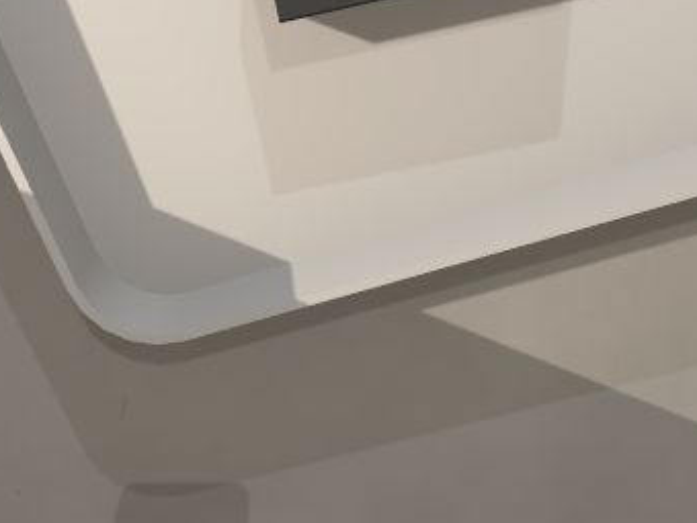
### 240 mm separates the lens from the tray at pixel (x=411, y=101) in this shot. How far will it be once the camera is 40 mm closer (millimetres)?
200 mm

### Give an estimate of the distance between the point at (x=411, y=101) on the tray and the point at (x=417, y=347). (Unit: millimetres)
78 mm

